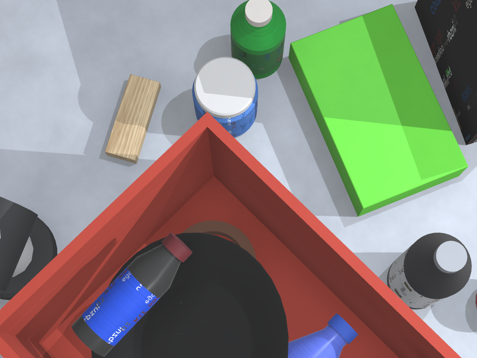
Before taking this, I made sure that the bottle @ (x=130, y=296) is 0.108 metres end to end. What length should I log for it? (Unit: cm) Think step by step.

Actual size = 10.8 cm, as given
Answer: 10.8 cm
